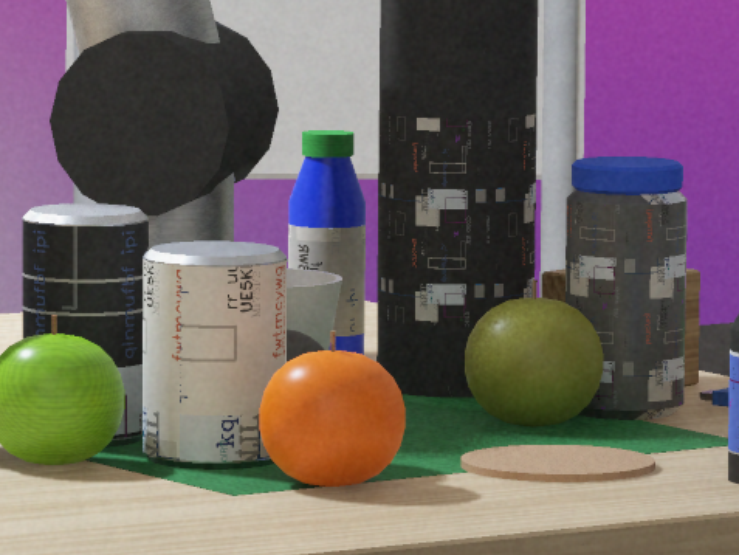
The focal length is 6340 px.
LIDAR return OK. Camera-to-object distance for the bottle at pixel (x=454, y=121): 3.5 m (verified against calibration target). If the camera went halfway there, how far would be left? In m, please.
1.75 m.
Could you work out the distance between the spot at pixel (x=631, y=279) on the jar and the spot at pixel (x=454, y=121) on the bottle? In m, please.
0.15 m.
